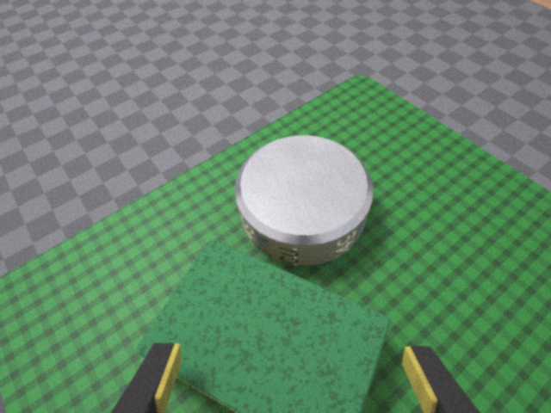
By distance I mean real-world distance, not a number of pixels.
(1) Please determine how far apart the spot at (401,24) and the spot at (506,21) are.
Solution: About 10.8 centimetres
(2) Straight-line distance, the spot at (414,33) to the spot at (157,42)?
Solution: About 26.9 centimetres
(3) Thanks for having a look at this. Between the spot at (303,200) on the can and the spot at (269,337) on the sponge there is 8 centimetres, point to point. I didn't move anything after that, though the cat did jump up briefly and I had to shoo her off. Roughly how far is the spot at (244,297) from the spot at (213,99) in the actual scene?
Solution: About 20.6 centimetres
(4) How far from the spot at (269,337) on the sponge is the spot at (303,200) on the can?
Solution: 8 centimetres
